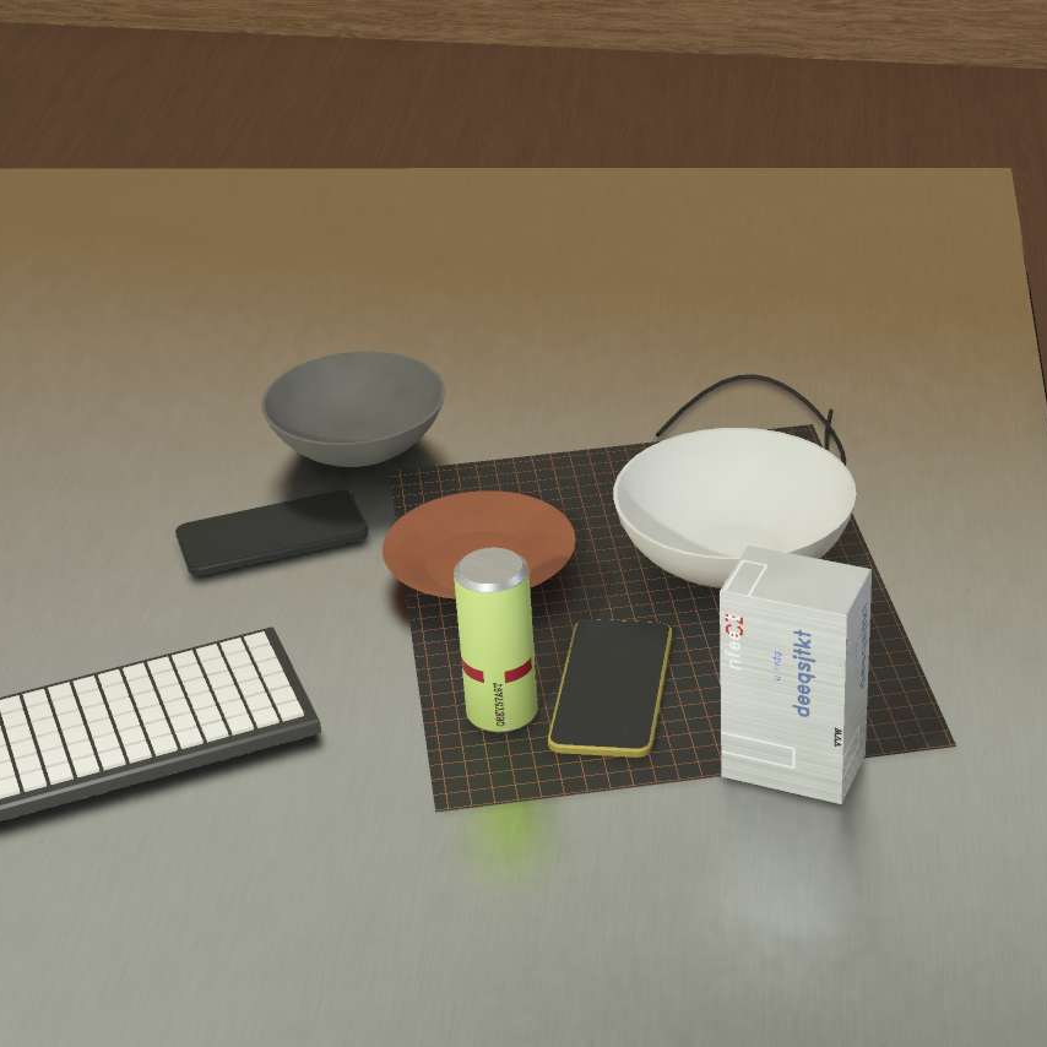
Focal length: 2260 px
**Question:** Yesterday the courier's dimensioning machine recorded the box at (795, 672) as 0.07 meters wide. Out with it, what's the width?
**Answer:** 0.07 meters.

